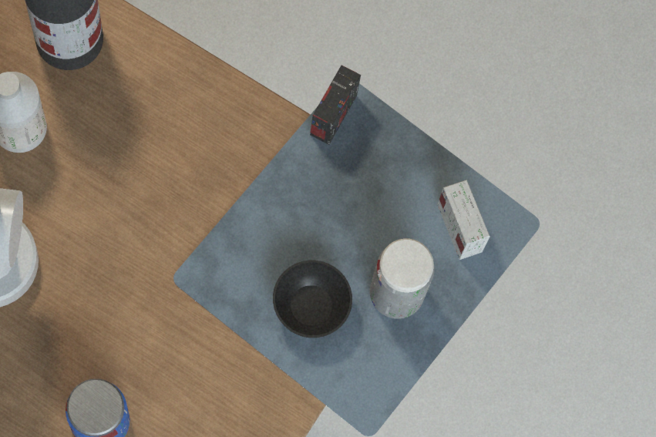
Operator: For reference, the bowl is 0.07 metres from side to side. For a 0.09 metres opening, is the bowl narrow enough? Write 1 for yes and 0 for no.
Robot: 1
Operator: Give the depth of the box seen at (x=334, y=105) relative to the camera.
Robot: 1.69 metres
